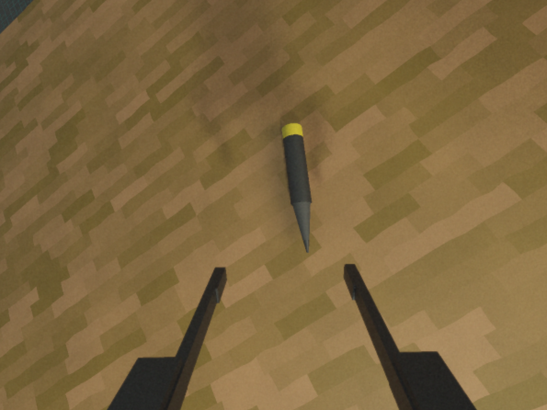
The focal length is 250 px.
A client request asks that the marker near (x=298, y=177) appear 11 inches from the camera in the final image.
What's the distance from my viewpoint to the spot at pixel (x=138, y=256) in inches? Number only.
10.6
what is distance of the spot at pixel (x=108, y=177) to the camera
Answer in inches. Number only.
11.8
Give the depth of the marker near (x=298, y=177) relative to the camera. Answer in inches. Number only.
8.2
